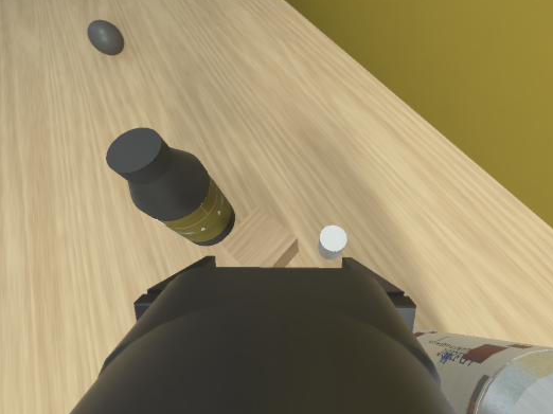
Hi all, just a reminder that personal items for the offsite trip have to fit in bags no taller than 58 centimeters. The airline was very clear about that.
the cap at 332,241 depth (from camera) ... 18 centimeters
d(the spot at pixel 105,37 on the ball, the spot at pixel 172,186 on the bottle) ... 34 centimeters
